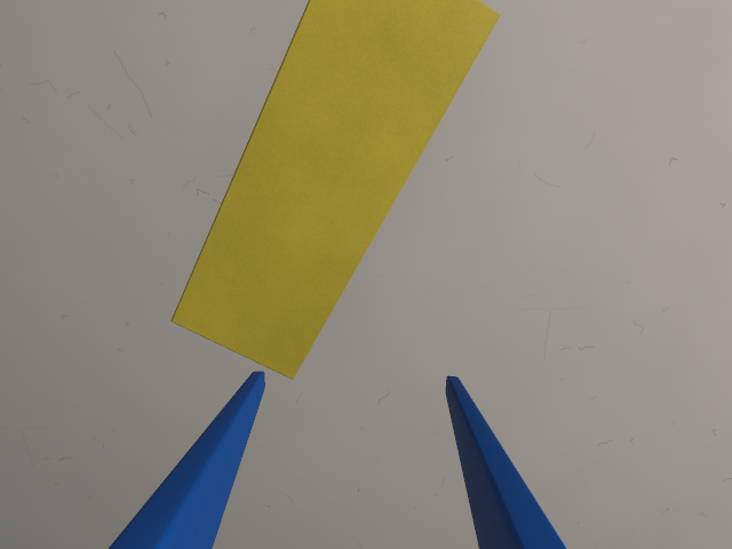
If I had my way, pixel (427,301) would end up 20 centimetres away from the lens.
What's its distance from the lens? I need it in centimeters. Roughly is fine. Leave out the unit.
22
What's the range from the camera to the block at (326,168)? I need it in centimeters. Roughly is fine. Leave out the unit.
15
